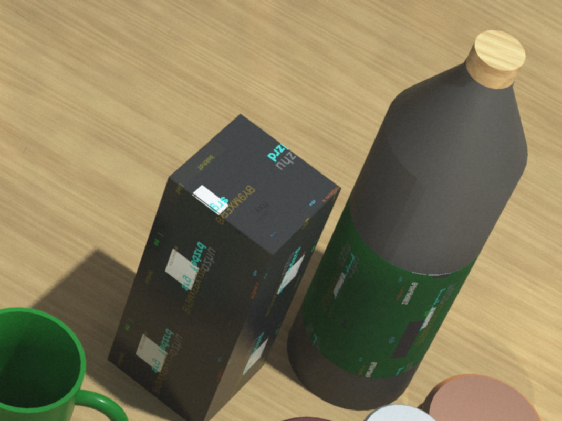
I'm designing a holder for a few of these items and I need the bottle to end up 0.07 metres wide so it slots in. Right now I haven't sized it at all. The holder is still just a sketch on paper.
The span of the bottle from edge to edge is 0.09 metres.
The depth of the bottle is 1.26 metres.
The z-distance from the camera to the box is 1.25 metres.
